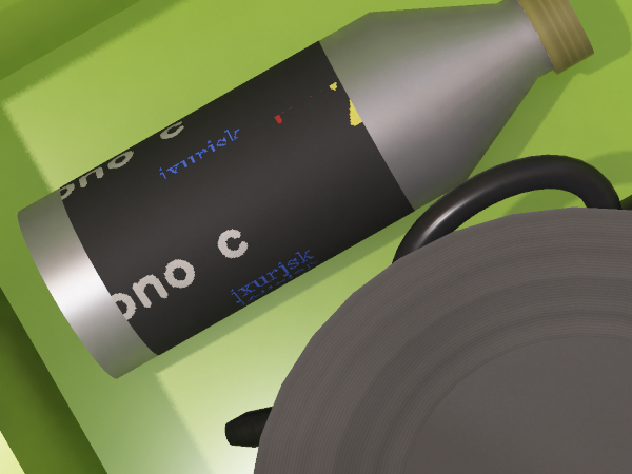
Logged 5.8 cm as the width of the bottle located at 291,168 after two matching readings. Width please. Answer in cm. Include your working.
Real size ≈ 5.8 cm (given)
Answer: 5.8 cm
